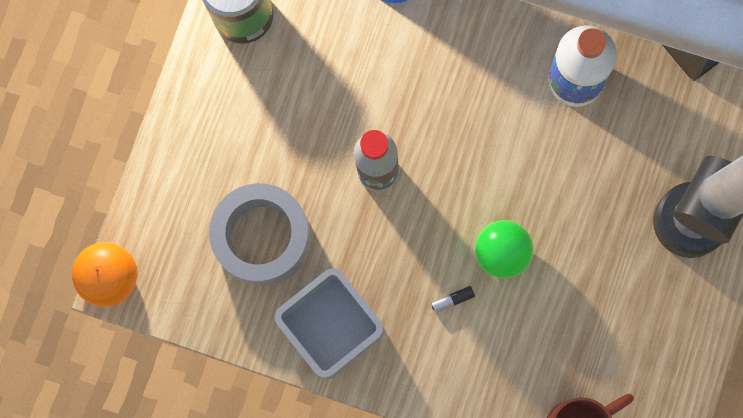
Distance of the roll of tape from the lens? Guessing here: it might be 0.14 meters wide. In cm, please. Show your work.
Actual size ≈ 11.3 cm
Opposite edges: (215, 257), (303, 213)
Apparent size = sqrt((303 - 215)^2 + (257 - 213)^2) = 98 px
Focal length ≈ 1310 px
Depth = focal length * actual size / apparent size = 1310 * 11.3 / 98 = 151.1 cm
